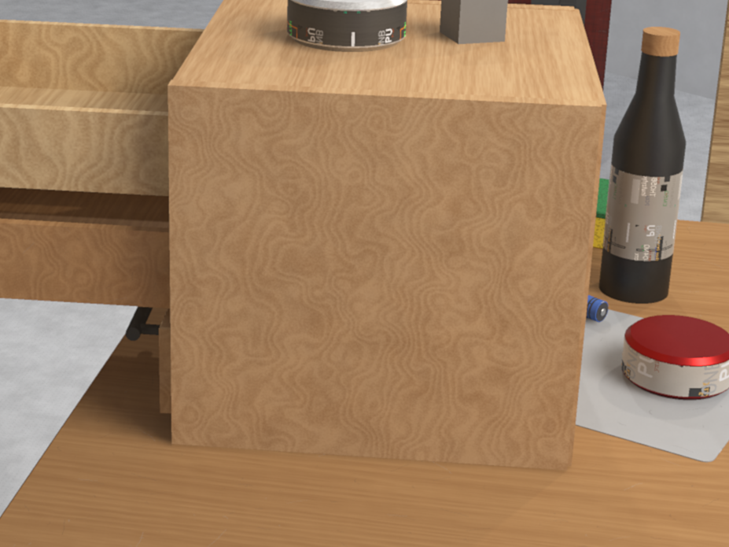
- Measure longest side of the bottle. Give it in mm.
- approximately 236 mm
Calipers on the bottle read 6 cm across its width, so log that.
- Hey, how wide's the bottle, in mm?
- 60 mm
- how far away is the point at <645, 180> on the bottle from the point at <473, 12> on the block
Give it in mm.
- approximately 281 mm
